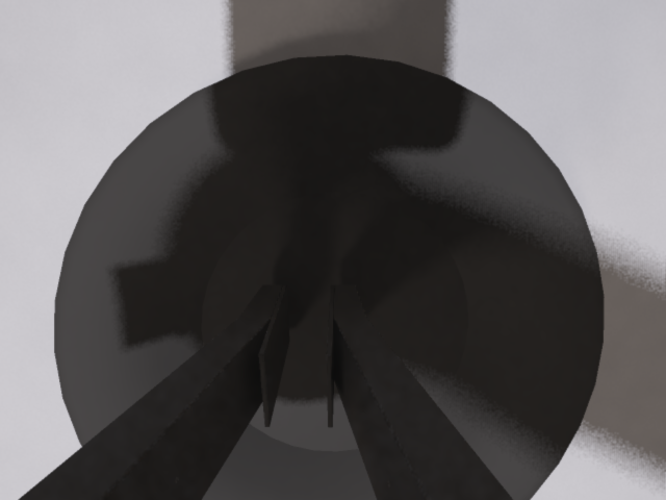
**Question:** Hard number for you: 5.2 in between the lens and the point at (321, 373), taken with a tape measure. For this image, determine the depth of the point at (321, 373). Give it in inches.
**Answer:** 5.2 in.

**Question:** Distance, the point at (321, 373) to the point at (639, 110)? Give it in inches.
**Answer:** 5.7 in.

